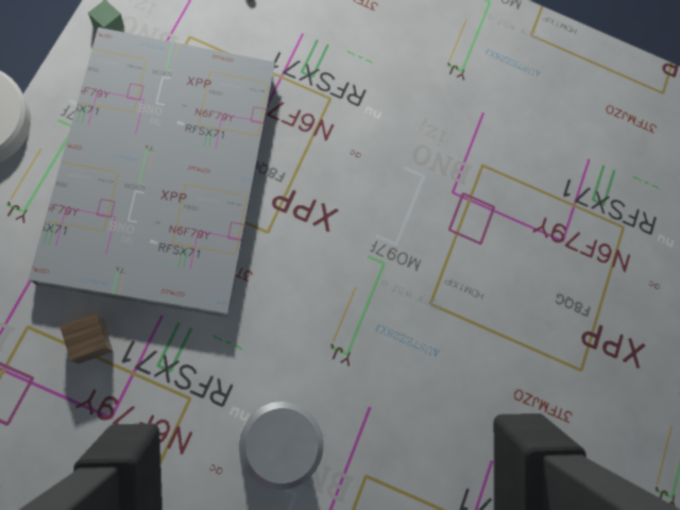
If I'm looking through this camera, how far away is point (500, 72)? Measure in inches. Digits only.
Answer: 26.1
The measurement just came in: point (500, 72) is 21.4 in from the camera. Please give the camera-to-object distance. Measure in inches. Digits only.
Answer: 21.4
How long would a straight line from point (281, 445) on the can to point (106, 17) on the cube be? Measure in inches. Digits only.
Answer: 13.4
